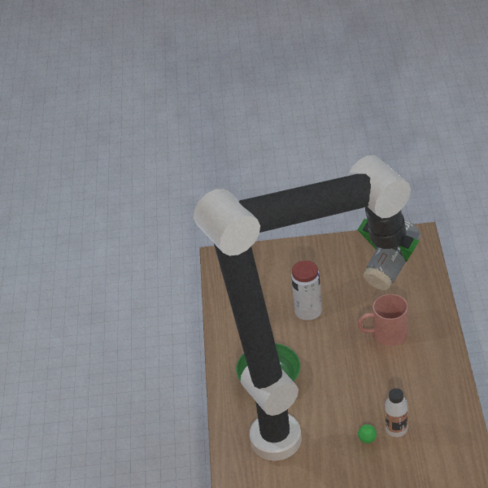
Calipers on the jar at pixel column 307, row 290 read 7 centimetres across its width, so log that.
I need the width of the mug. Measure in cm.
Approximately 11 centimetres
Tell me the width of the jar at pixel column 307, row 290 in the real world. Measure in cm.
7 centimetres
